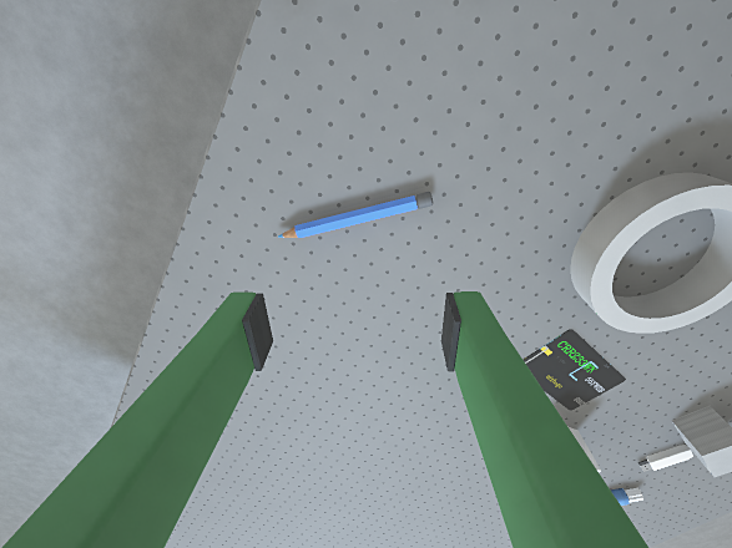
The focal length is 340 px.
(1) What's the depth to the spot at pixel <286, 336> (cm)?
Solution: 25.9 cm
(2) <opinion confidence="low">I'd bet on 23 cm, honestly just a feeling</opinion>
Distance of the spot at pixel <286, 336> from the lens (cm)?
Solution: 25.9 cm
